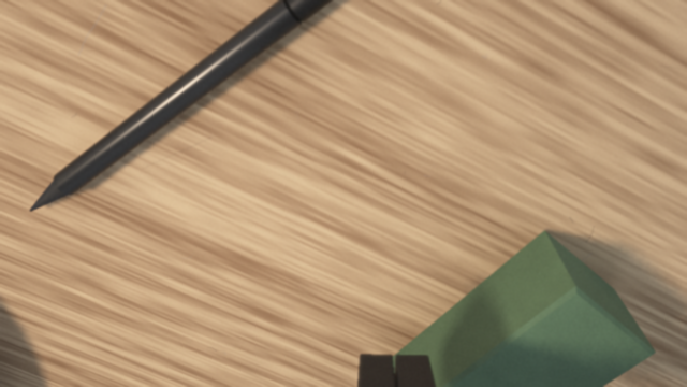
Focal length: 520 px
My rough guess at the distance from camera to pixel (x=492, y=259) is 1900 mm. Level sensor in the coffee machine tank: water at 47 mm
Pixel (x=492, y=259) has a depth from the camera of 164 mm.
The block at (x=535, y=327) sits 137 mm from the camera.
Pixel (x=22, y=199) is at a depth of 166 mm.
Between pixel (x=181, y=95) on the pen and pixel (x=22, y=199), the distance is 71 mm.
